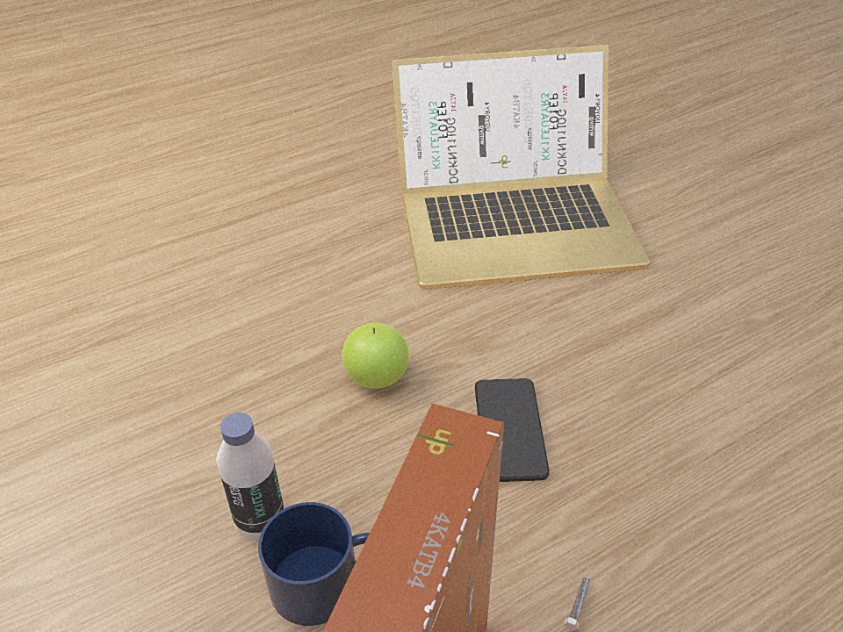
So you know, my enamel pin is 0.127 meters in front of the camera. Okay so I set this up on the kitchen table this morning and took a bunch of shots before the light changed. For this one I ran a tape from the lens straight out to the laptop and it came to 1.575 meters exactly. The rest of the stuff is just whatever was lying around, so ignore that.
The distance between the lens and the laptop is 1.575 meters.
